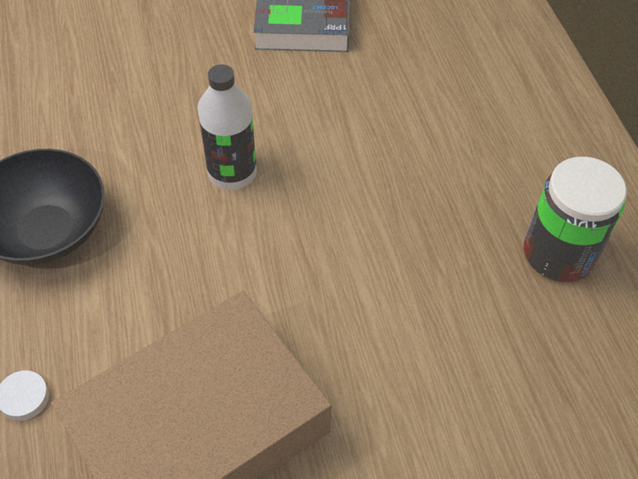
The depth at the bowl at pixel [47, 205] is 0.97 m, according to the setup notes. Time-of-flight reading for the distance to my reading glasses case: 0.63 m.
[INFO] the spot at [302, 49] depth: 1.123 m
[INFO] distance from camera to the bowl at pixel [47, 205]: 0.97 m
